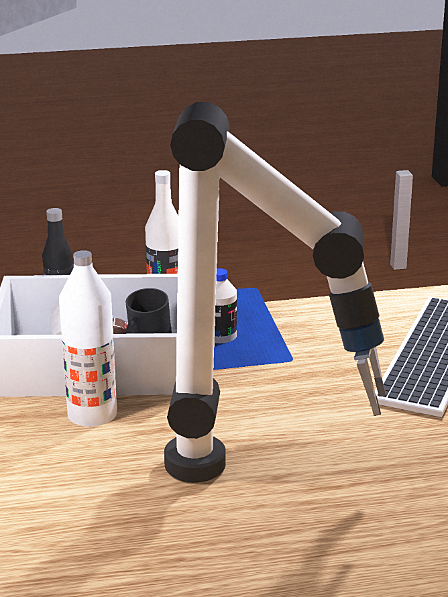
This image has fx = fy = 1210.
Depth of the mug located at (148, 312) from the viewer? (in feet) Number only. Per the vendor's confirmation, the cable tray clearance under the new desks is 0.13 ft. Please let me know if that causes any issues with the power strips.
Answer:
7.3
